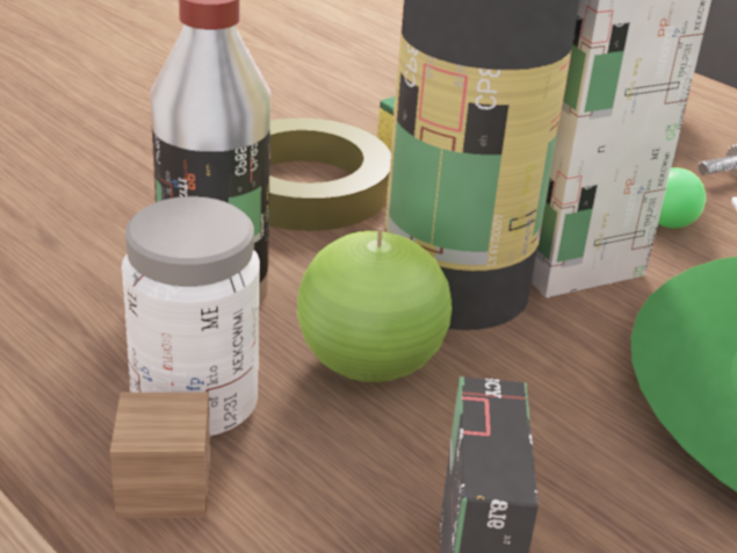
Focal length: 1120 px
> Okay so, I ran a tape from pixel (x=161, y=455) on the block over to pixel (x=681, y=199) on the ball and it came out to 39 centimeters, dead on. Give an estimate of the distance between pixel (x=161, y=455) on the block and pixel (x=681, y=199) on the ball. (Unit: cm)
39 centimeters
